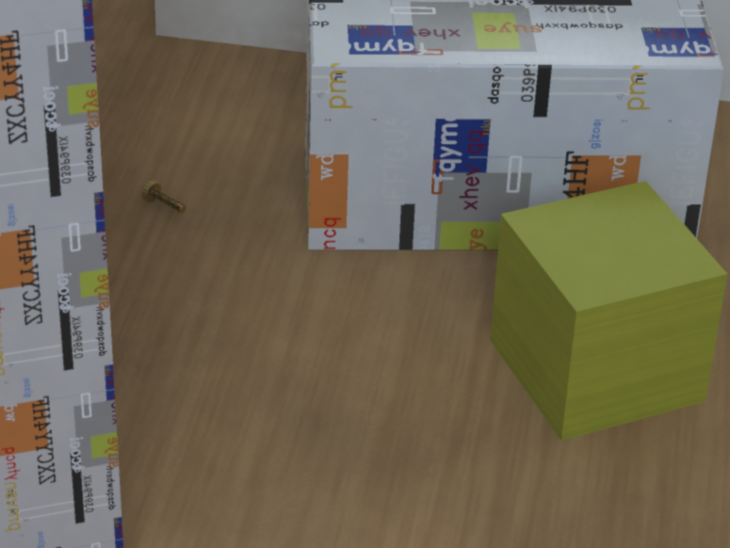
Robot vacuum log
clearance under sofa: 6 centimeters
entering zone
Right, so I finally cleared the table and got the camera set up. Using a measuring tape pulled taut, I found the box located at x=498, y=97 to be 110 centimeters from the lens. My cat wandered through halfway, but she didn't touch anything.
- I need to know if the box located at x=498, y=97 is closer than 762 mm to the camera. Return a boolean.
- False
